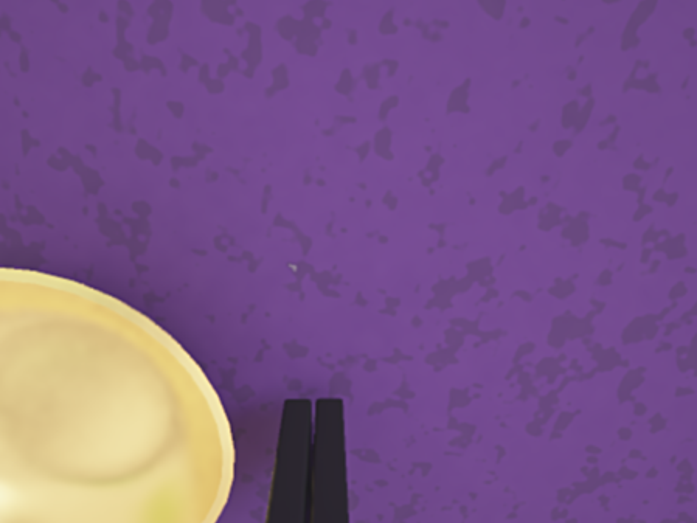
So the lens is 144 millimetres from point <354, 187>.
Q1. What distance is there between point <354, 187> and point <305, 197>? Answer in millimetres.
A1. I get 16 millimetres.

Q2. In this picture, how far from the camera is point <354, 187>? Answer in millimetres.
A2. The stated value is 144 millimetres.

